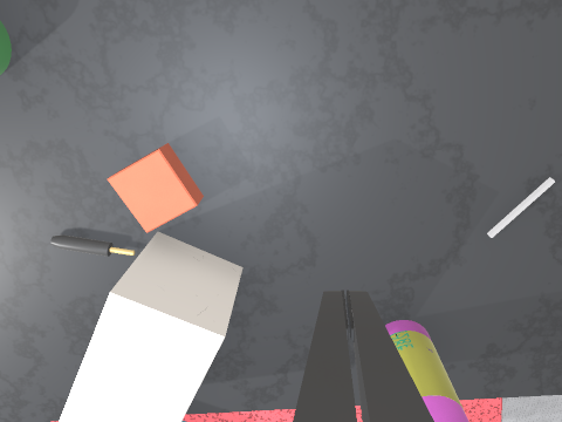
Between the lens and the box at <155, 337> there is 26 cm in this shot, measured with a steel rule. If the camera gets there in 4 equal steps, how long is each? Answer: 6.5 cm
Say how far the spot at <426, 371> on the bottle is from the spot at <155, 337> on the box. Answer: About 18.4 cm
